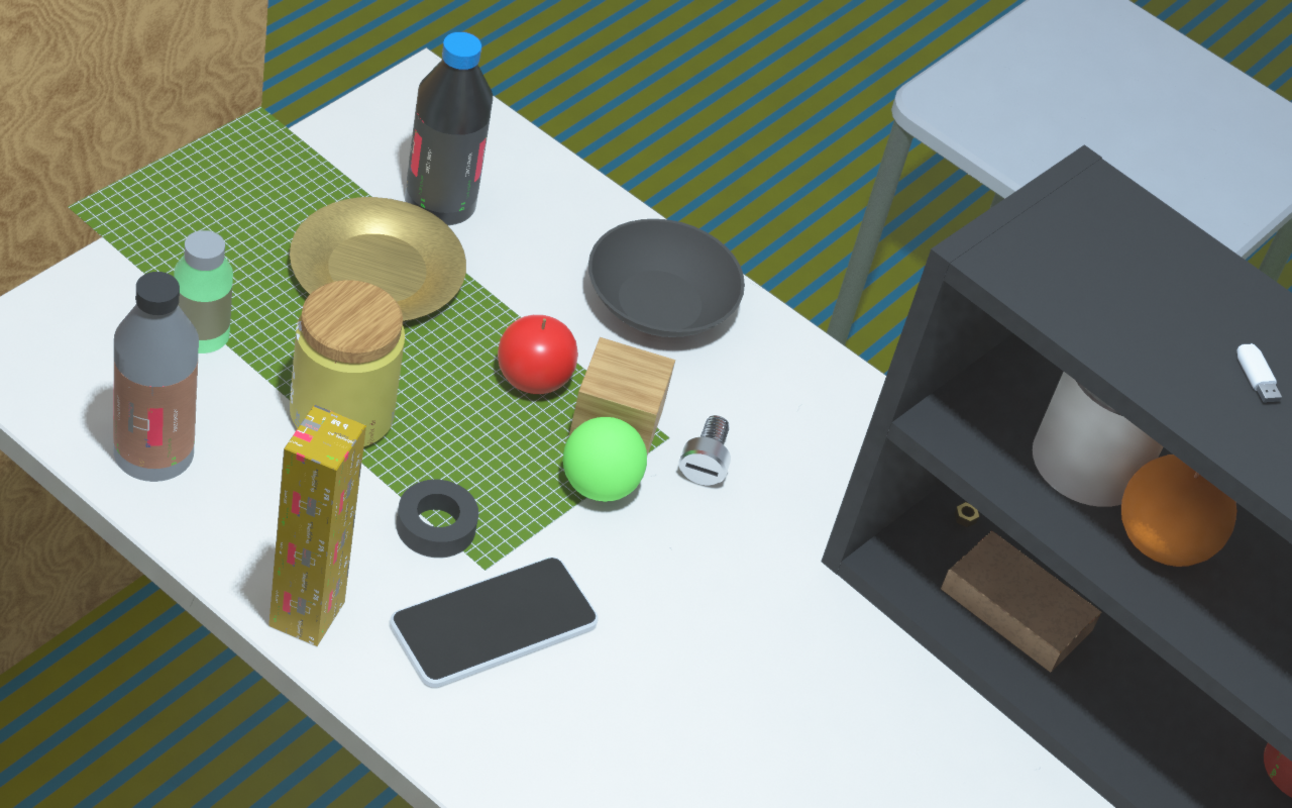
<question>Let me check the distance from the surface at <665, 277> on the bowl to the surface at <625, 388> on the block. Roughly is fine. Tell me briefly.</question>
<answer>About 0.2 metres, straight-line.</answer>
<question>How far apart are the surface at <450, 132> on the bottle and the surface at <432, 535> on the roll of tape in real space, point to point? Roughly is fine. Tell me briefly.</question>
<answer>Close to 0.4 metres.</answer>
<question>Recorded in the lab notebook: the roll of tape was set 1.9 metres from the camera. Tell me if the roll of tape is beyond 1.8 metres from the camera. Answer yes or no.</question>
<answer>yes</answer>
